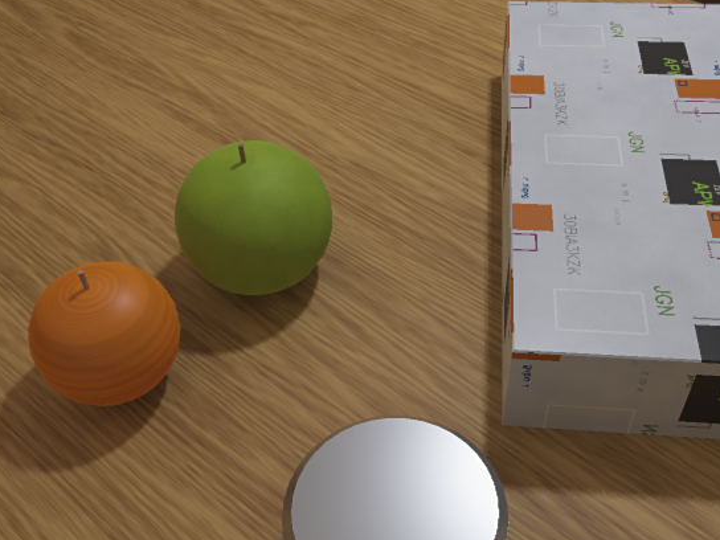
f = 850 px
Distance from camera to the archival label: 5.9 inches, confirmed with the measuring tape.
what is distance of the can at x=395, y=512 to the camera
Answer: Its depth is about 12.4 inches.
